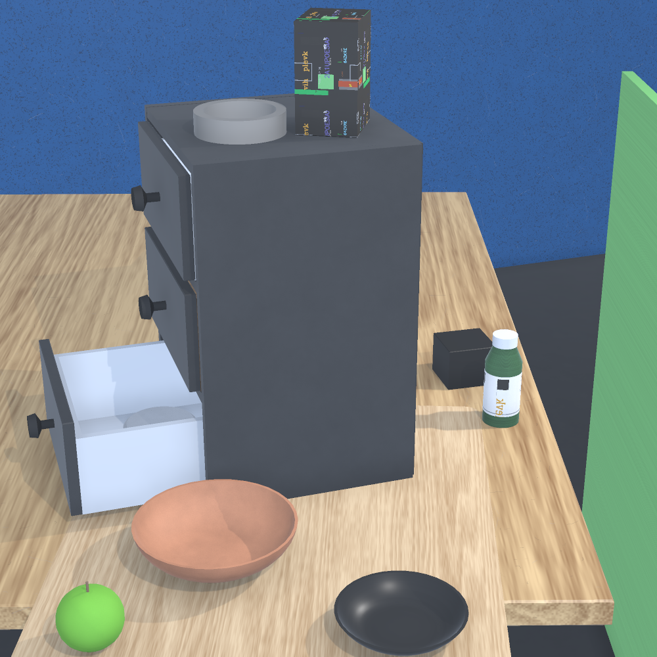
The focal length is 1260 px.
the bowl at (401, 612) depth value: 46.7 inches
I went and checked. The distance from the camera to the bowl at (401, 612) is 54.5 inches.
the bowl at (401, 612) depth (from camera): 54.5 inches
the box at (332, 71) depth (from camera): 58.3 inches
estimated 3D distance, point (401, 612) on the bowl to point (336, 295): 15.1 inches
